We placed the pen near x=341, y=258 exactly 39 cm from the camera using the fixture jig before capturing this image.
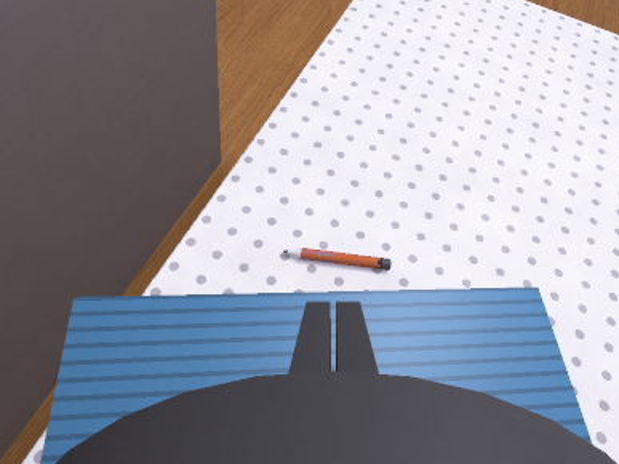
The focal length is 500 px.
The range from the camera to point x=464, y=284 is 40.2 cm.
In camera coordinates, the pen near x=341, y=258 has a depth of 39 cm.
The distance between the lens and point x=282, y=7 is 156.5 cm.
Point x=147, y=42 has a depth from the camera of 71.5 cm.
